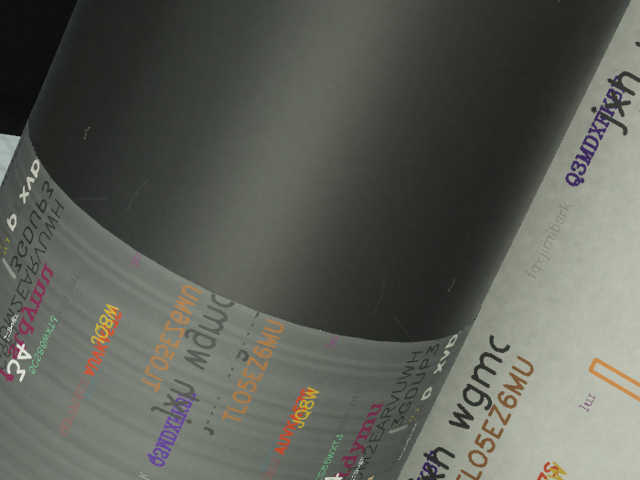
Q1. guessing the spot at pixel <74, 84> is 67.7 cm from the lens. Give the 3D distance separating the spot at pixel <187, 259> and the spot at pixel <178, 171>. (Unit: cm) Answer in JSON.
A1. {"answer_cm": 1.5}

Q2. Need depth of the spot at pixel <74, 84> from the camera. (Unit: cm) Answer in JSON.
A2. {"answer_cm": 54.5}

